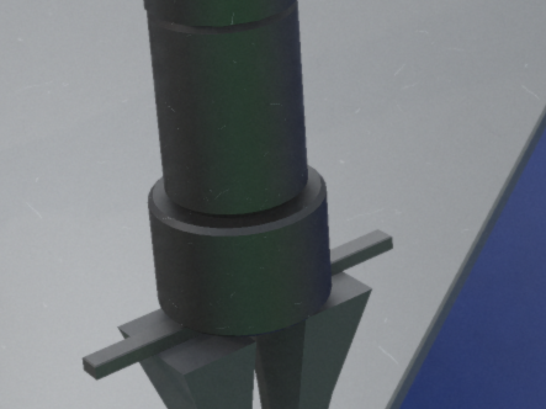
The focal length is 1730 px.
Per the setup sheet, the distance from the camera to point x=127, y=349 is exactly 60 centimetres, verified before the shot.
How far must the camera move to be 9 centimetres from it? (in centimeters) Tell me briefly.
Going by the figure you gave, it's 51 centimetres.
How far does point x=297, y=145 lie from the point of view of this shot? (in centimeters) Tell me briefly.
It's 58.8 centimetres away.
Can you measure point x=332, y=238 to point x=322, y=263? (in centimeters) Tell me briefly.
I get 44.8 centimetres.
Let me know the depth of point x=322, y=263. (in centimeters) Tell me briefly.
That's 60.7 centimetres.
